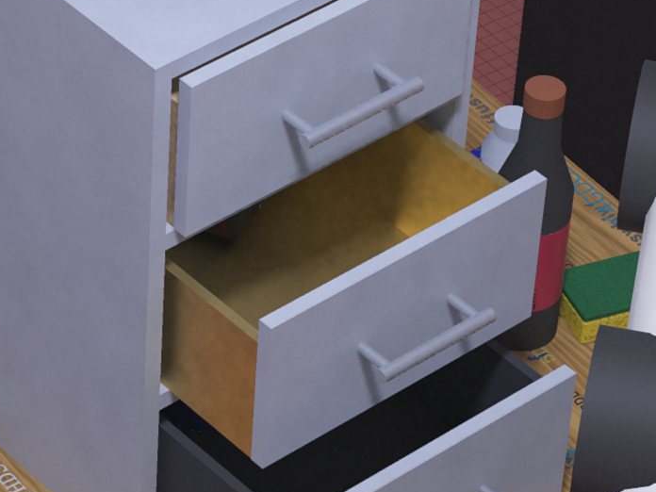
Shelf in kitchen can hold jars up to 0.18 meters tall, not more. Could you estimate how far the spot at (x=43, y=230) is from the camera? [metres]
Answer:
2.67 meters
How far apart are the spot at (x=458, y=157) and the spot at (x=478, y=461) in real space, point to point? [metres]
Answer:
0.21 meters
